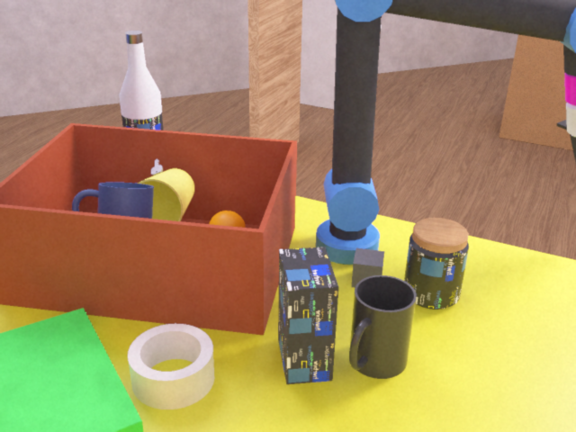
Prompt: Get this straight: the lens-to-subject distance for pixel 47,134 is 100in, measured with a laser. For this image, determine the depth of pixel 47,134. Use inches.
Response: 100in

